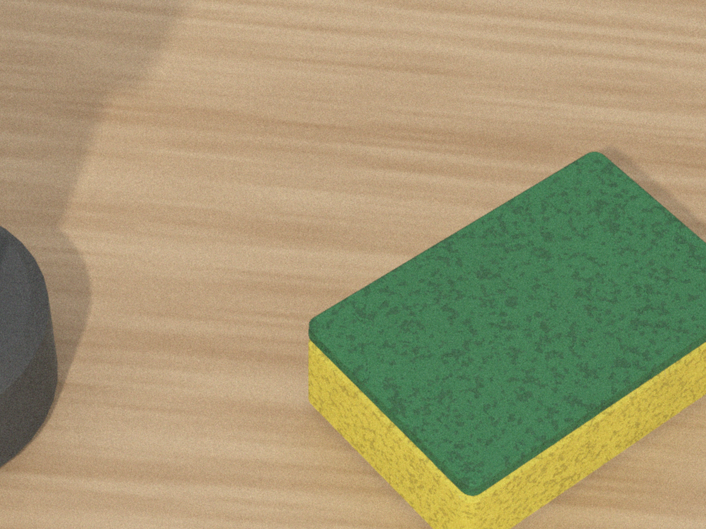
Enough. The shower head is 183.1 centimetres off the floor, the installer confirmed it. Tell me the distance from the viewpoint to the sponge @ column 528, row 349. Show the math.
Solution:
True size: about 10.5 cm
Endpoints: (363, 456), (691, 230)
Size in pixels = sqrt((691 - 363)^2 + (456 - 230)^2) = 398 px
Focal length: about 2230 px
Distance = focal length * true size / size in pixels = 2230 * 10.5 / 398 = 58.8 cm
